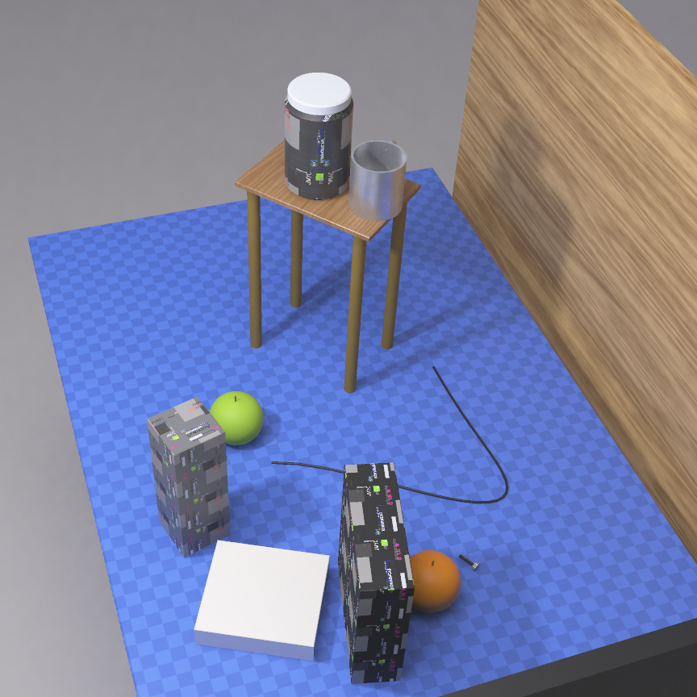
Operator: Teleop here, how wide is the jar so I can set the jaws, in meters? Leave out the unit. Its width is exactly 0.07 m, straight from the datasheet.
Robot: 0.07
